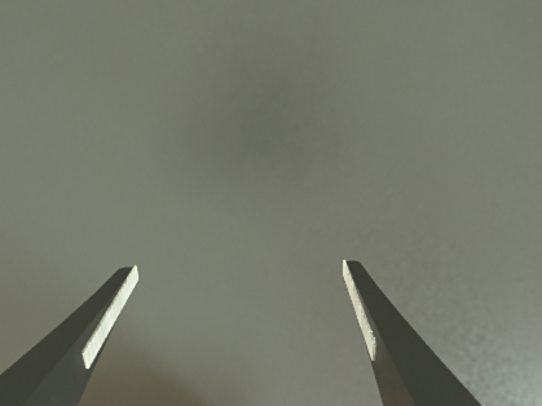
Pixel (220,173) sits 15.6 centimeters from the camera.
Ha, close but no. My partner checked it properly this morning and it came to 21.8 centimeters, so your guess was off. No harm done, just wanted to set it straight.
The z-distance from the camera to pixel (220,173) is 21.8 centimeters.
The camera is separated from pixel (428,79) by 19.8 centimeters.
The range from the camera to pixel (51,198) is 22.4 centimeters.
